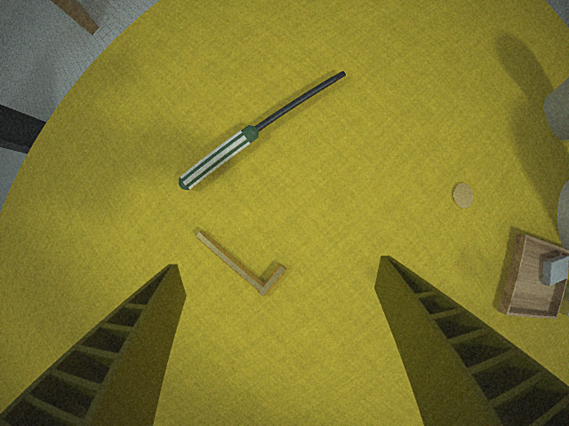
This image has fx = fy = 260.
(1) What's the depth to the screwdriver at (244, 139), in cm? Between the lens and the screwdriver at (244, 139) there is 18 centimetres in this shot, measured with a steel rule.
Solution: 18 centimetres
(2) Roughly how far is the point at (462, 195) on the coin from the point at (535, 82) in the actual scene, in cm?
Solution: 19.1 centimetres
